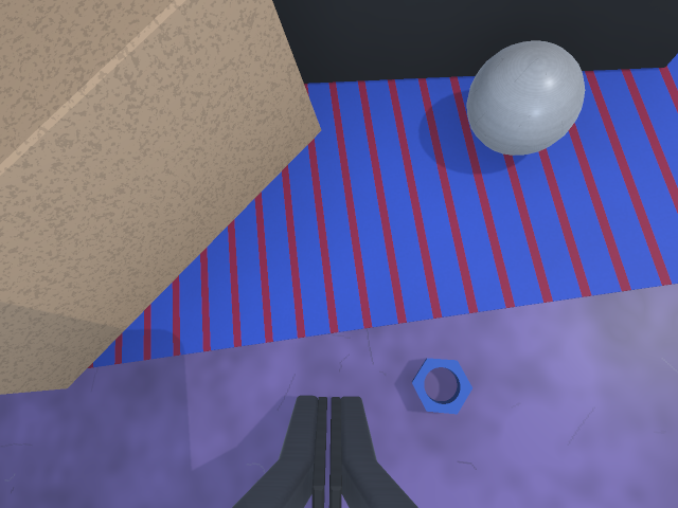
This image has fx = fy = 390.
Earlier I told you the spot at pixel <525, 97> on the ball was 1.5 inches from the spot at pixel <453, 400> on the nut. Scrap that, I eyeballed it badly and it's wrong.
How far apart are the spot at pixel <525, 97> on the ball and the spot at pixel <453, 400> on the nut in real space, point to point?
3 inches
